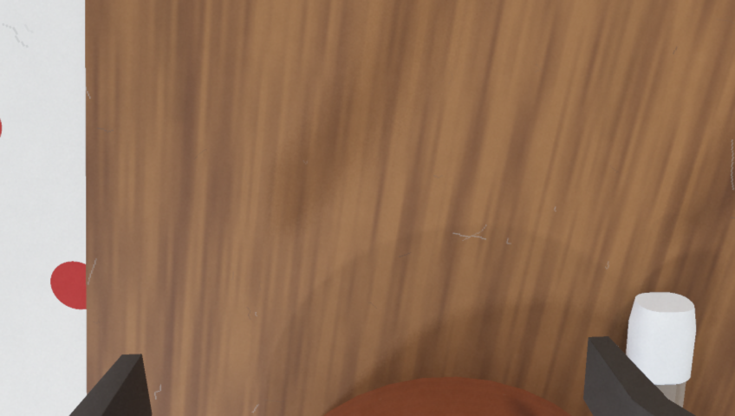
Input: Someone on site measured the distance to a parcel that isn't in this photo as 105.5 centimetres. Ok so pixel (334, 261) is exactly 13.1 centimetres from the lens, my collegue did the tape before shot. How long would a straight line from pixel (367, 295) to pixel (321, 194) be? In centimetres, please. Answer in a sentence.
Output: I get 2.5 centimeters.
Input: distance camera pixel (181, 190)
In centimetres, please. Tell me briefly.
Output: 12.7 centimeters.
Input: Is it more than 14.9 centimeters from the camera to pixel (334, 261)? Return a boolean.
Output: False
